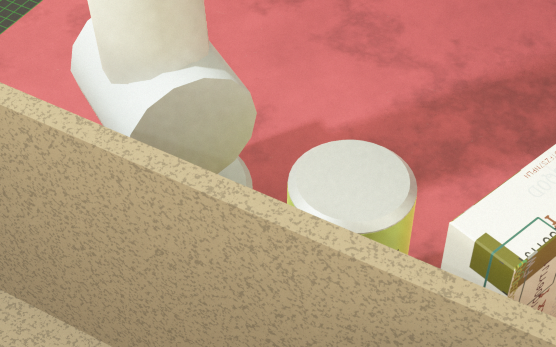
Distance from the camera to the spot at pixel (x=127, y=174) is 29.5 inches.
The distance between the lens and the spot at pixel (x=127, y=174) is 29.5 inches.
